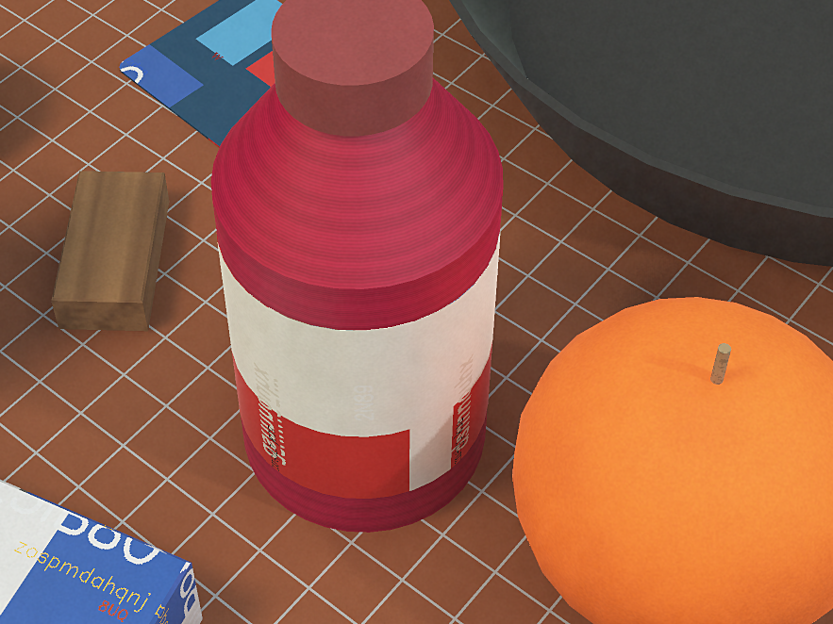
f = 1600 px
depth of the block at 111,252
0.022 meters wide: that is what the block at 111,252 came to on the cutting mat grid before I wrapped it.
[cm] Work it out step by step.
True span ≈ 2.2 cm (given)
Edges: (64, 243), (159, 258)
Span in the image = sqrt((159 - 64)^2 + (258 - 243)^2) = 96 px
Depth = focal length * true span / span in the image = 1600 * 2.2 / 96 = 36.7 cm
